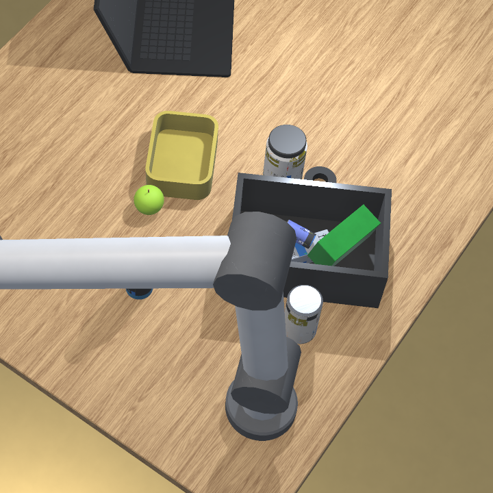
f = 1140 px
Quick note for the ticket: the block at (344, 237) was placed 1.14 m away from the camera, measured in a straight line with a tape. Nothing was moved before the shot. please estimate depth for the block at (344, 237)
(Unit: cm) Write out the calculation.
Distance from the camera = 114.0 cm (your figure)
So the depth is 114.0 cm.
